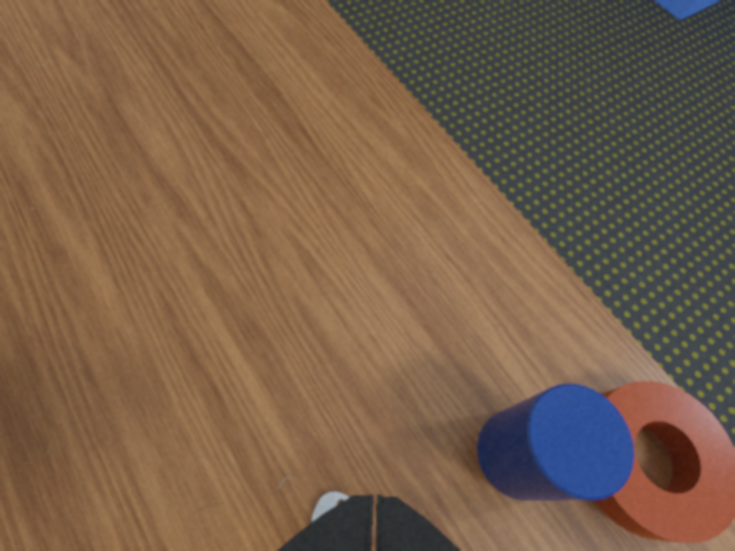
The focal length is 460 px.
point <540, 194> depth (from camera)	115cm
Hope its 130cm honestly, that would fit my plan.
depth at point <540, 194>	115cm
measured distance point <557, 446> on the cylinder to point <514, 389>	7cm
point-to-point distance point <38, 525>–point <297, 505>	11cm
